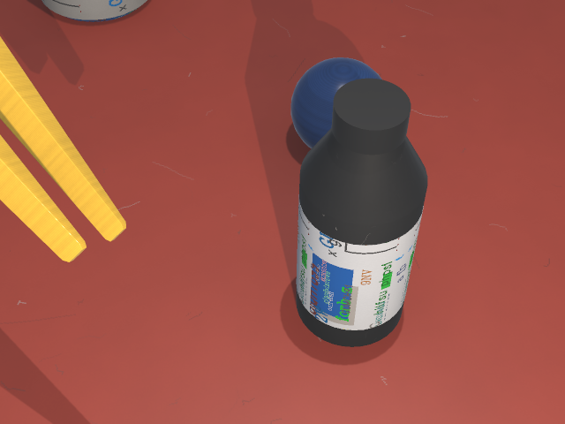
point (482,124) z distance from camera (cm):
50.7
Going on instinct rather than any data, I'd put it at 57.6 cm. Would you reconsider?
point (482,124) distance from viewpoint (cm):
50.7
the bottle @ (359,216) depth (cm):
33.3
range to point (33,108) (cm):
29.2
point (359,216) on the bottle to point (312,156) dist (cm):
3.4
